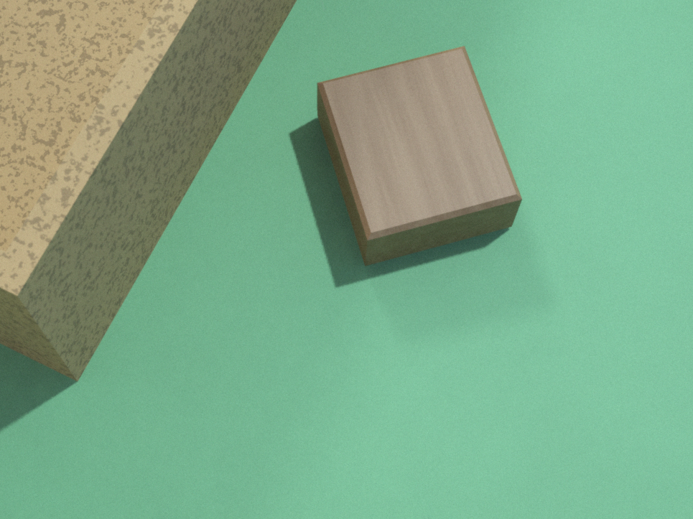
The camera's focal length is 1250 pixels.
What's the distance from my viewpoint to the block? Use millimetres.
roughly 348 mm
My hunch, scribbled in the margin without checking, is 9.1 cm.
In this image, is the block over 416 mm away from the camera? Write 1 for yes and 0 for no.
0
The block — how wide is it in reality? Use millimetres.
roughly 47 mm
